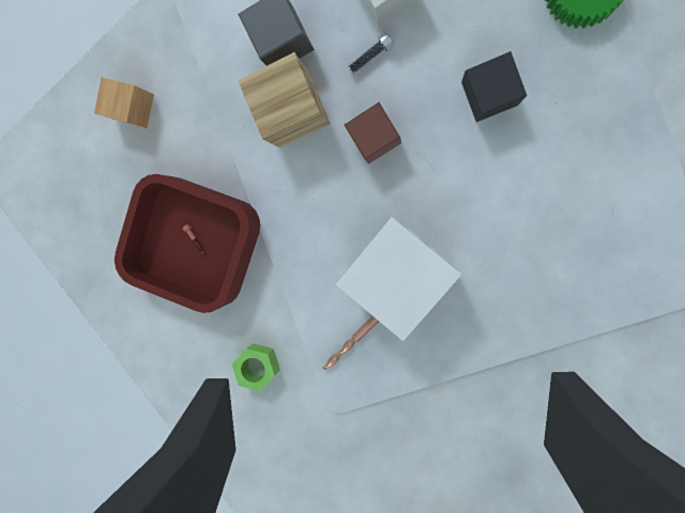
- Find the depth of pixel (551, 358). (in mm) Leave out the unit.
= 376
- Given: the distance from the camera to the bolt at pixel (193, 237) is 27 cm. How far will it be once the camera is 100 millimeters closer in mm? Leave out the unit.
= 170
